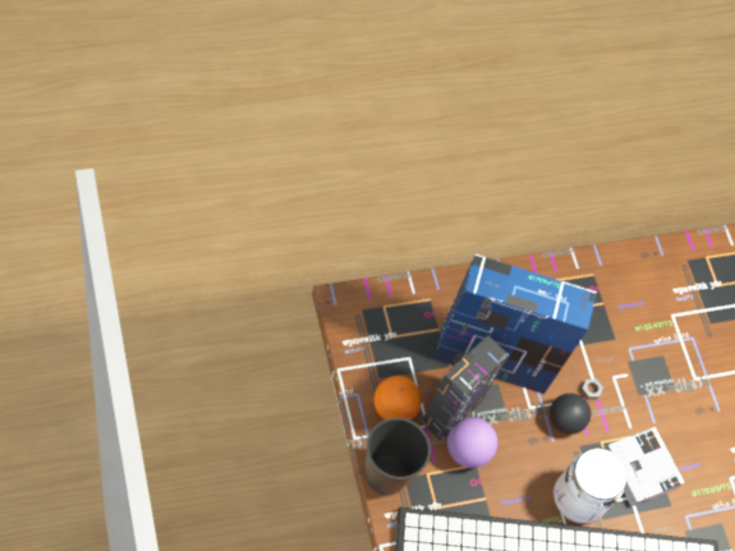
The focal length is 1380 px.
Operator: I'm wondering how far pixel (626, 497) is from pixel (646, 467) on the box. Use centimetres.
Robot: about 5 cm
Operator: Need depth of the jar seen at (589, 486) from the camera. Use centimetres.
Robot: about 177 cm
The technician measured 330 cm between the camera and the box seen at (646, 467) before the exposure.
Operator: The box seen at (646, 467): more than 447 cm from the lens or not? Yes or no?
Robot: no
